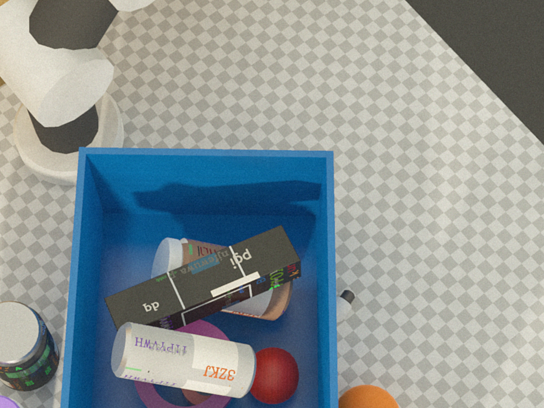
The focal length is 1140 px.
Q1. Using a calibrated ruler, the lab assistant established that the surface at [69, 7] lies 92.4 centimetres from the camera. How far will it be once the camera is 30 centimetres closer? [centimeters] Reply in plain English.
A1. That would be 62.4 centimetres.

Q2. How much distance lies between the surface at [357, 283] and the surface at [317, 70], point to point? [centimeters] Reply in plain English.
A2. I get 23.1 centimetres.

